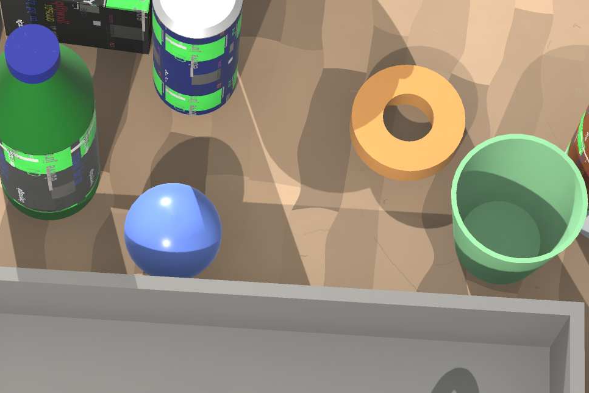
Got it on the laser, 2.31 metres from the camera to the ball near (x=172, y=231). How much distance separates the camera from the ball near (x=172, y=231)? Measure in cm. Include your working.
Depth = 231.0 cm (given)
So the depth is 231.0 cm.
